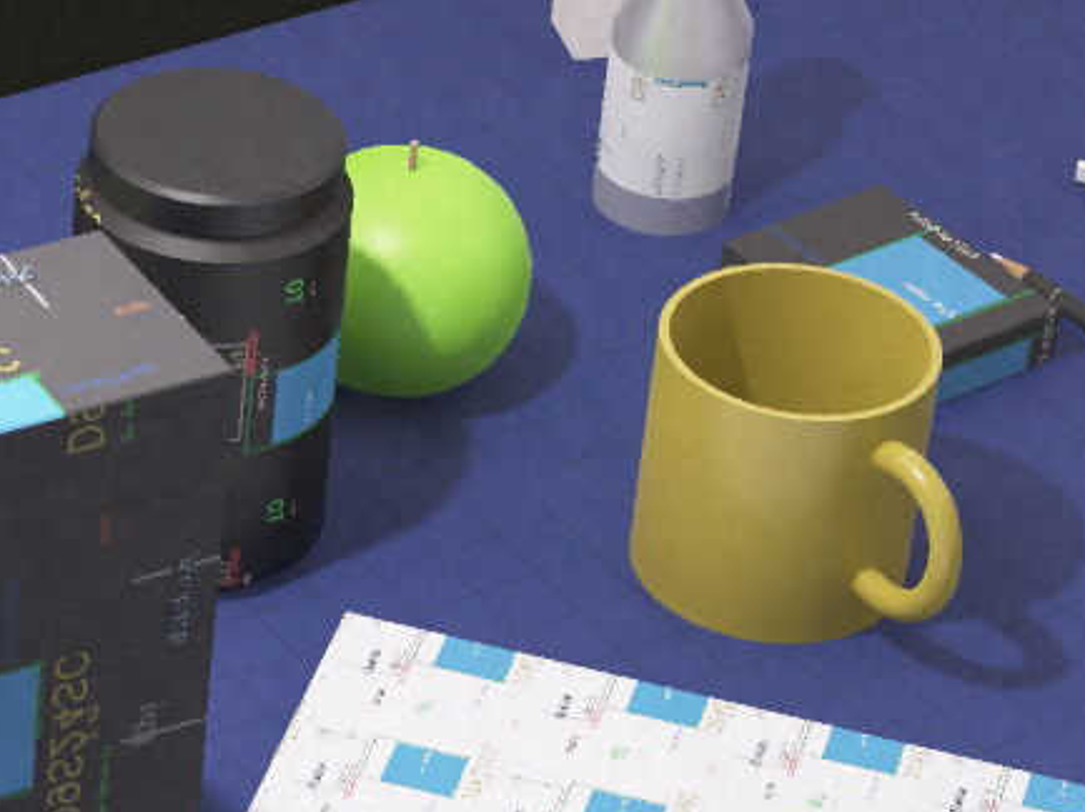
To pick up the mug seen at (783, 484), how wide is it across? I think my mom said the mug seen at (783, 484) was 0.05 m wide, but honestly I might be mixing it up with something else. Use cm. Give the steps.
Depth ≈ 167.8 cm
Edge pixels: (642, 453), (925, 453)
Apparent span = 925 - 642 = 283 px
Focal length ≈ 5530 px
Real span = depth * apparent span / focal length = 167.8 * 283 / 5530 = 8.6 cm
